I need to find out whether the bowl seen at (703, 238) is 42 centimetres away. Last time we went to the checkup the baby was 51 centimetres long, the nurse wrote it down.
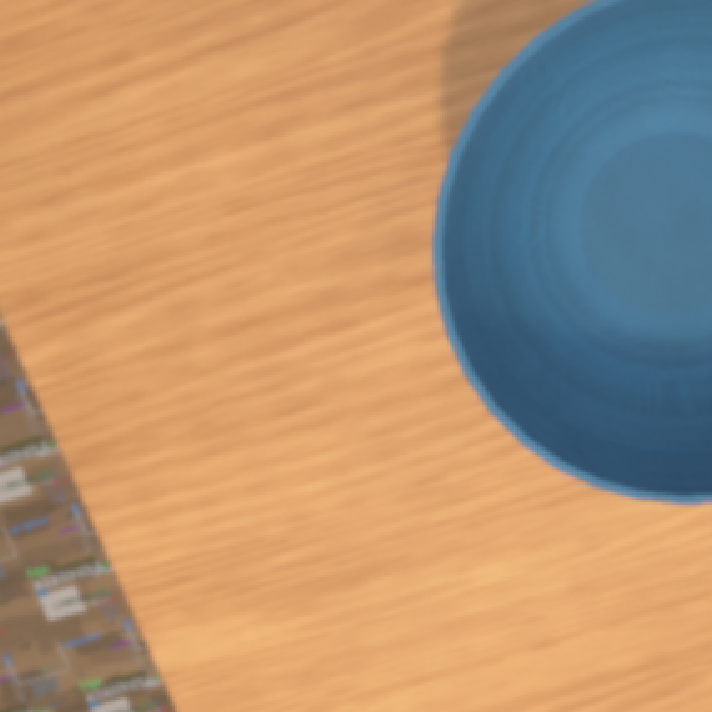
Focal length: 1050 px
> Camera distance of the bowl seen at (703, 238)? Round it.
about 34 centimetres
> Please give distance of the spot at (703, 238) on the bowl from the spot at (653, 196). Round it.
about 2 centimetres
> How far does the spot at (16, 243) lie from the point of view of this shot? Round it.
about 38 centimetres
